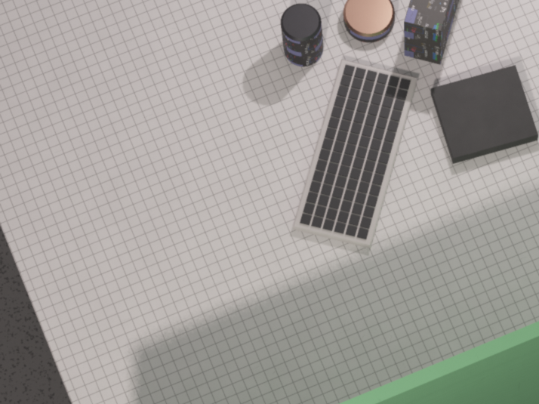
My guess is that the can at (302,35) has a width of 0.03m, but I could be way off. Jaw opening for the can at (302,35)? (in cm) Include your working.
Depth ≈ 458.4 cm
Edge pixels: (282, 36), (321, 32)
Apparent size = √((321 - 282)² + (36 - 32)²) = 39 px
Focal length ≈ 2850 px
Real size = depth · apparent size / focal length = 458.4 · 39 / 2850 = 6.3 cm
